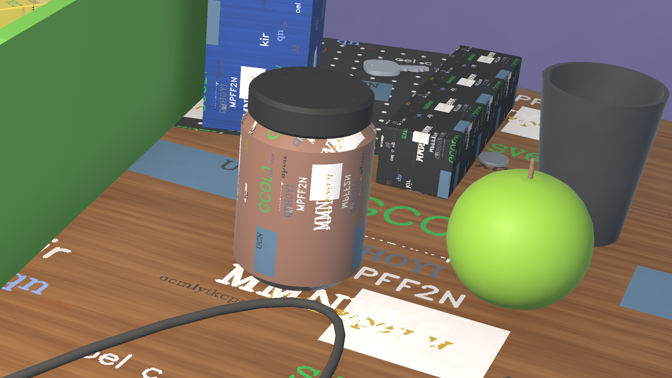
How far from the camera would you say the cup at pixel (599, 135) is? 64.3 centimetres
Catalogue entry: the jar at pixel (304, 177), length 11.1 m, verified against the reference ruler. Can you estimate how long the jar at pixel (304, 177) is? It looks closer to 11.1 centimetres, so I'd double-check that 11.1 m.
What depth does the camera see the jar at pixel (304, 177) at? 57.4 centimetres
